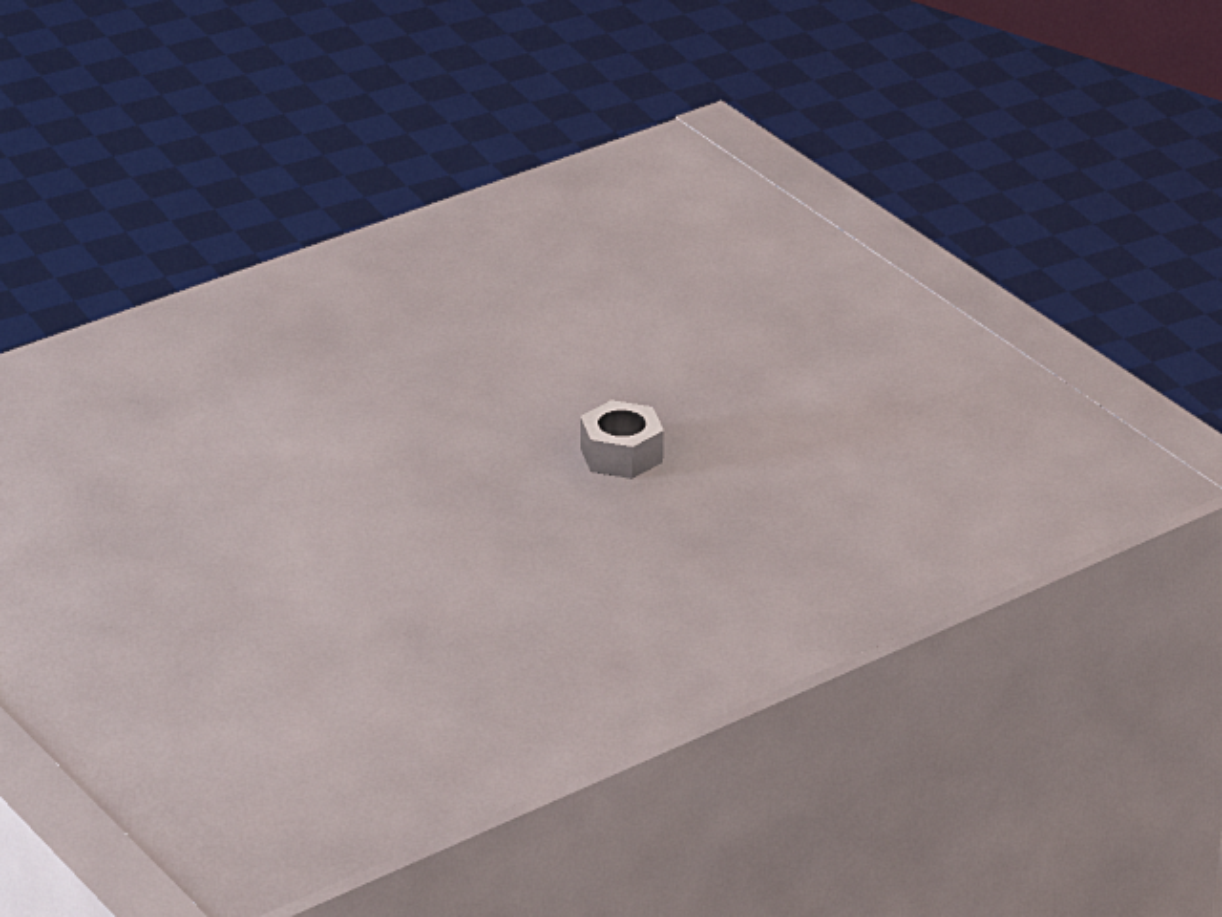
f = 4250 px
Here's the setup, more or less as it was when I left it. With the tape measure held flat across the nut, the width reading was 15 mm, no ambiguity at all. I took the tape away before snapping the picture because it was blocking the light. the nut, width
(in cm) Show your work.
Actual span = 1.5 cm (as stated)
So the width is 1.5 cm.
